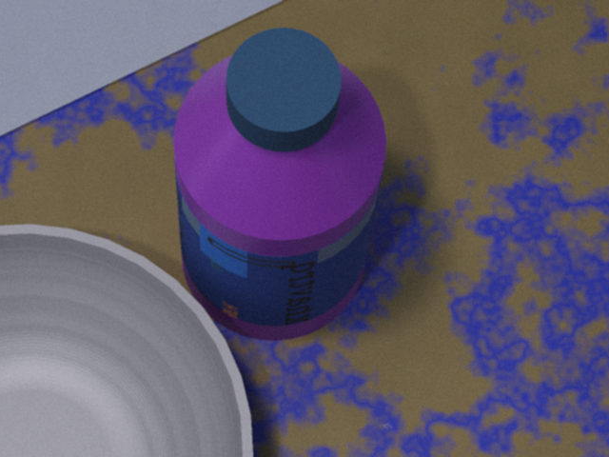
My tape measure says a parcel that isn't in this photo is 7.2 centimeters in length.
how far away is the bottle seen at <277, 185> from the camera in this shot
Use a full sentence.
Relative to the camera, the bottle seen at <277, 185> sits at a depth of 50.7 centimeters.
